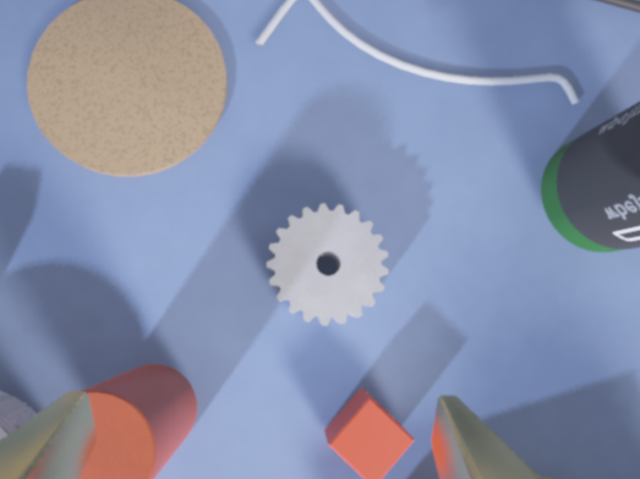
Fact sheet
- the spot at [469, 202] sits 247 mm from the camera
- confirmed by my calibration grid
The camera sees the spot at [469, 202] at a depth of 247 mm.
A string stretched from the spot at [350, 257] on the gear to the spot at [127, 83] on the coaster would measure 131 mm.
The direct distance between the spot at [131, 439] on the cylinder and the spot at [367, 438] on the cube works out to 93 mm.
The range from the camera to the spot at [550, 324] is 242 mm.
